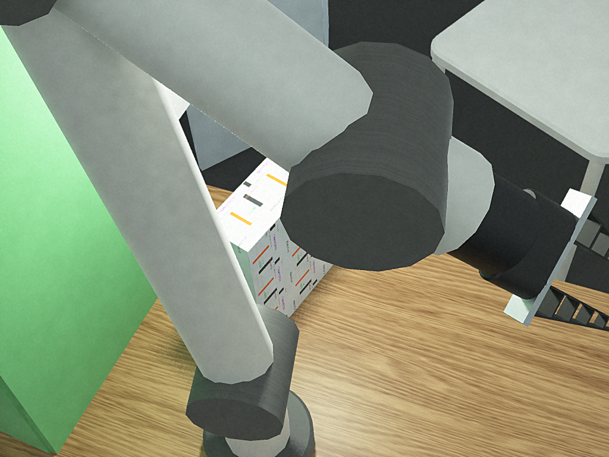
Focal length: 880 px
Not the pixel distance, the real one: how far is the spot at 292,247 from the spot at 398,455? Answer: 26.4 centimetres
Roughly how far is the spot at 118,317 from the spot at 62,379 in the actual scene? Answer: 10.7 centimetres
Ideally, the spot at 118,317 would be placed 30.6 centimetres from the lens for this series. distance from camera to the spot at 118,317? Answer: 104.9 centimetres
